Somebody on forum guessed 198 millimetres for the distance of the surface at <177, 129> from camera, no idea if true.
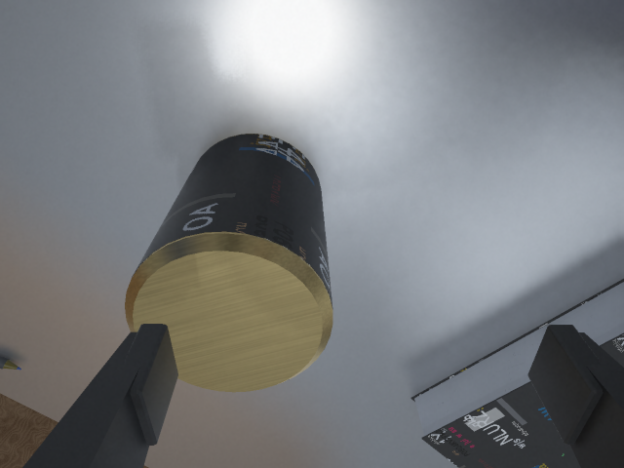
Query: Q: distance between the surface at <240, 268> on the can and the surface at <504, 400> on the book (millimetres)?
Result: Around 237 millimetres
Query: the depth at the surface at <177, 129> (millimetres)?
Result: Around 226 millimetres
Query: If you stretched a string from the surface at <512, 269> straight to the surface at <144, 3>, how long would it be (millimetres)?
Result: Around 255 millimetres
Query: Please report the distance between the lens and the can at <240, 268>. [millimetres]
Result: Around 138 millimetres
